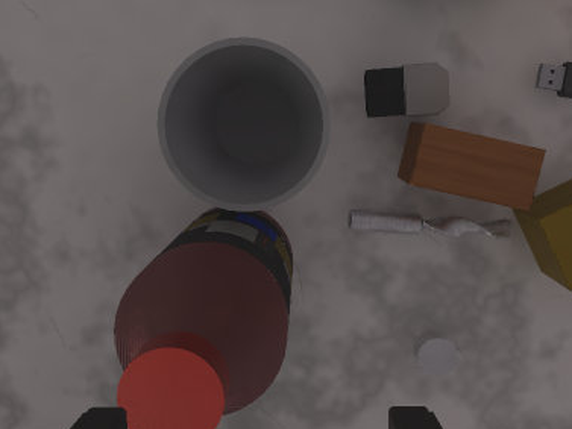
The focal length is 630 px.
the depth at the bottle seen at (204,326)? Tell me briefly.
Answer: Depth: 0.195 m.
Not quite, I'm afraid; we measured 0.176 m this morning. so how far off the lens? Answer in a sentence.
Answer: The camera is 0.176 m from the bottle seen at (204,326).
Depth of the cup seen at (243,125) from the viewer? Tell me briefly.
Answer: 0.292 m.
